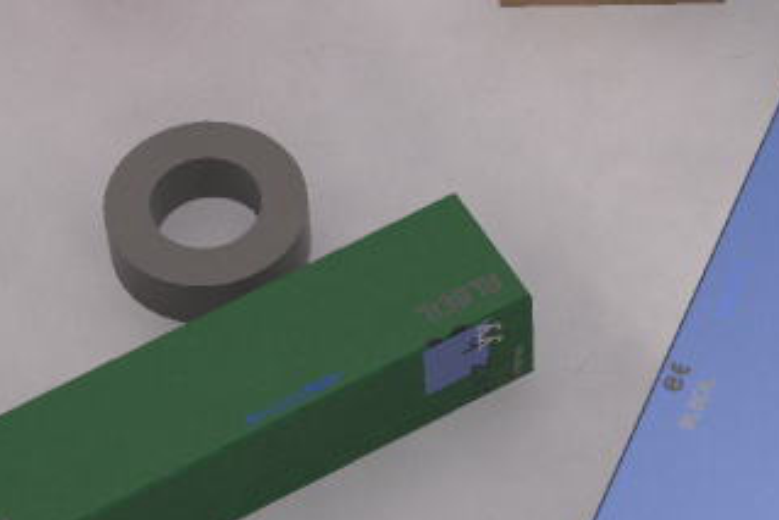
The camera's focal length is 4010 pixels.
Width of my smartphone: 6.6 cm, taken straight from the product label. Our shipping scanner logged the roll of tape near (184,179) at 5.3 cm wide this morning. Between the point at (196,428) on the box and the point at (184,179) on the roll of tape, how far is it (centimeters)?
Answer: ~9.4 cm.
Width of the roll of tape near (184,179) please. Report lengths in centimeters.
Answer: 5.3 cm.
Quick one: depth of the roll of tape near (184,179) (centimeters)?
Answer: ~102 cm.
